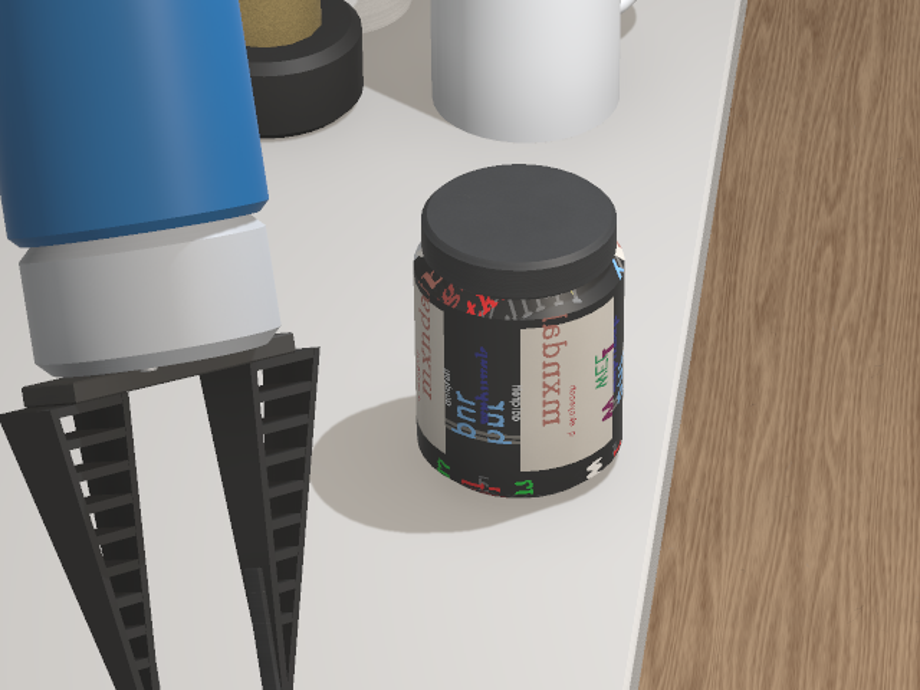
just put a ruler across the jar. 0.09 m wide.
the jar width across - 0.09 m
